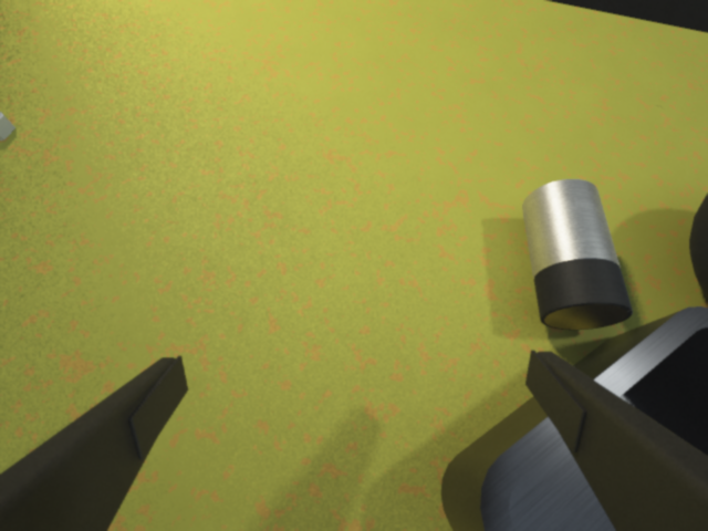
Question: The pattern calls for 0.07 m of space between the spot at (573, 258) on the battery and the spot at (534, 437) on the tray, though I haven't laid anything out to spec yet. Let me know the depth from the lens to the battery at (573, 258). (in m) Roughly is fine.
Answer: about 0.15 m

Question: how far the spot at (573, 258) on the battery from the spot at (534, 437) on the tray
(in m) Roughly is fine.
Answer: about 0.08 m

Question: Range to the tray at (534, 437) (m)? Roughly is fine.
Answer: about 0.11 m

